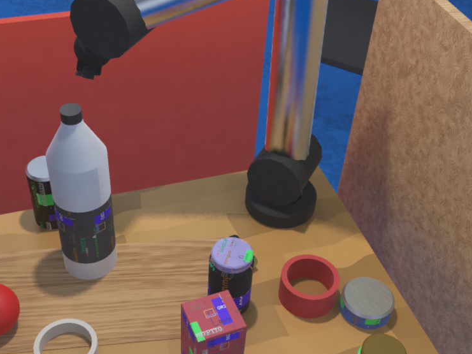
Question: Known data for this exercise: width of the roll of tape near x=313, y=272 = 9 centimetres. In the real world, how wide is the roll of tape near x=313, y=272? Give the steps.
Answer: Real size ≈ 9.0 cm (as stated)
No estimate is needed, so the answer is 9.0 cm.
